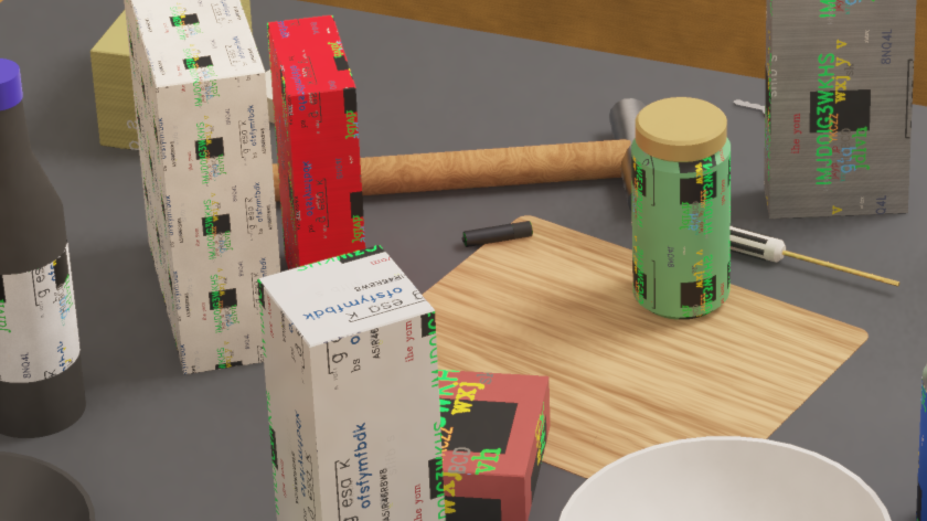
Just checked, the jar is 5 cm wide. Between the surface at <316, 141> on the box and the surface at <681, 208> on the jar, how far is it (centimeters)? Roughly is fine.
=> Around 19 cm
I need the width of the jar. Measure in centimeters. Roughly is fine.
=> 5 cm
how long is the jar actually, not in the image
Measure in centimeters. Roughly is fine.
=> Around 12 cm
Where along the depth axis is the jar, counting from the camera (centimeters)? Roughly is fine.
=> Around 167 cm
